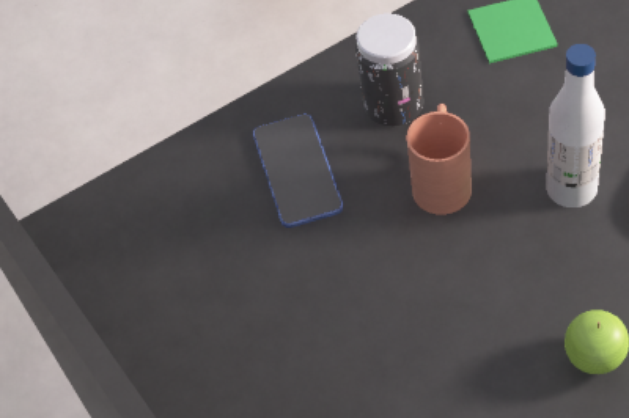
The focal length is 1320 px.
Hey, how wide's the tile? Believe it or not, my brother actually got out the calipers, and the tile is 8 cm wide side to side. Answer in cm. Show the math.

True size = 8.0 cm (given)
There's nothing to calculate: the width is 8.0 cm.
